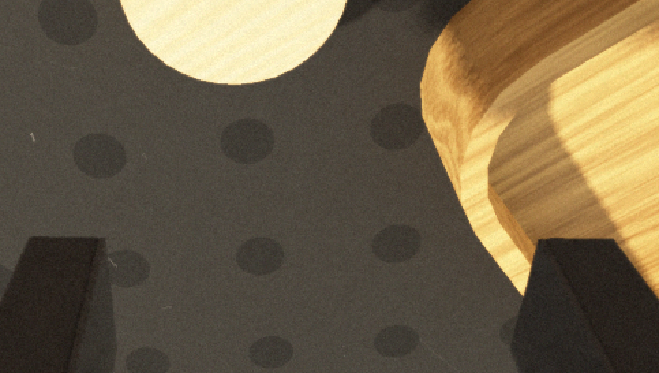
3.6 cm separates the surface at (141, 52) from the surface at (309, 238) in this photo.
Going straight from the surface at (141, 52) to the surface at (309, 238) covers 3.6 cm.
